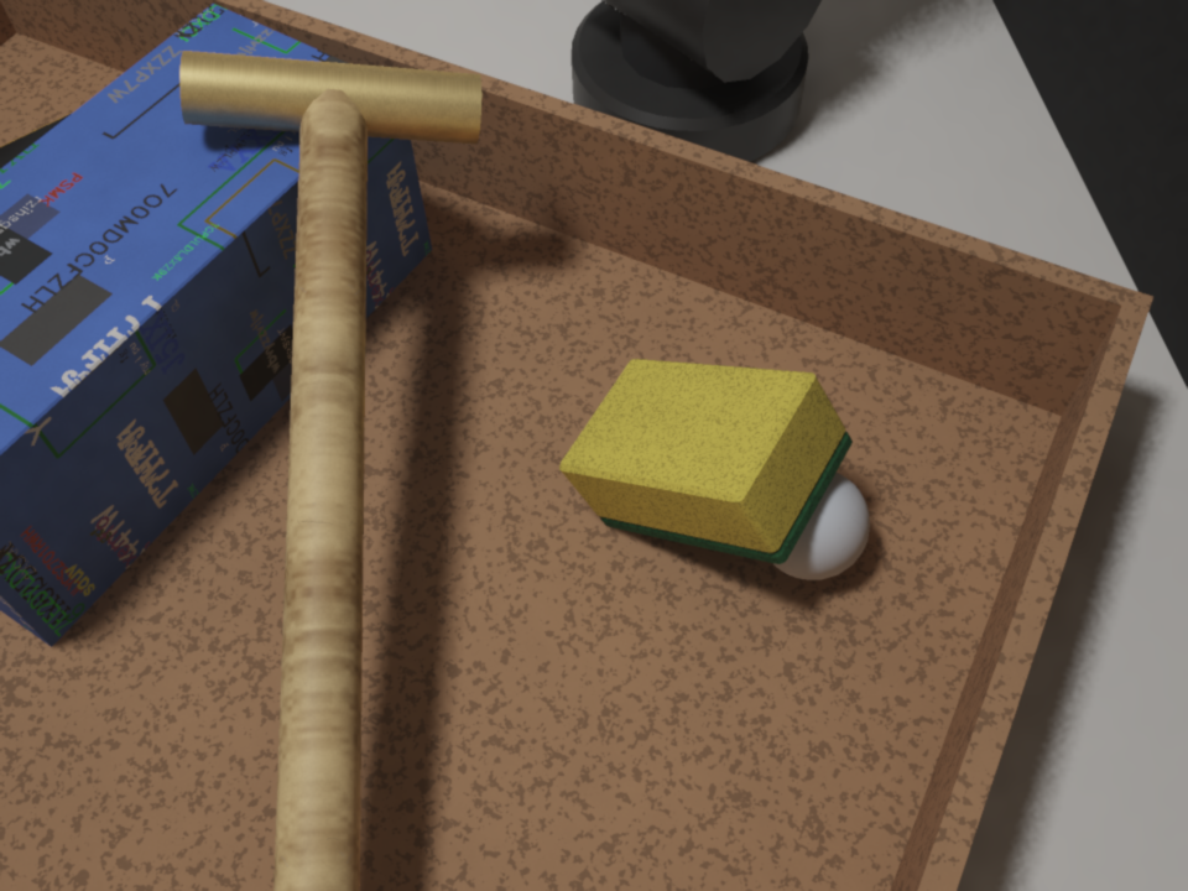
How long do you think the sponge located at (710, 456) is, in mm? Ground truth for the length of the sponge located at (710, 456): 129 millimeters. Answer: It's 129 millimeters long.
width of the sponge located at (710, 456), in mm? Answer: 90 millimeters
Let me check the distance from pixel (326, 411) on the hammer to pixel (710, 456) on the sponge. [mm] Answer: Straight line: 177 millimeters.
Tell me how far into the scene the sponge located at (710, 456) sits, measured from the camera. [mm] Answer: The camera is 549 millimeters from the sponge located at (710, 456).
